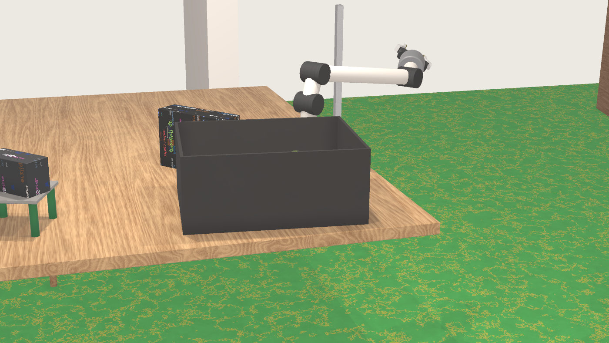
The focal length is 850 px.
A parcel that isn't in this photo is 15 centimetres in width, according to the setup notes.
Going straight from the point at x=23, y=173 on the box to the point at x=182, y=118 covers 53 centimetres.
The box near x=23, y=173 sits 174 centimetres from the camera.
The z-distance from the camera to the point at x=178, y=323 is 312 centimetres.
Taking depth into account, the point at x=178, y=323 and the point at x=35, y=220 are 144 centimetres apart.
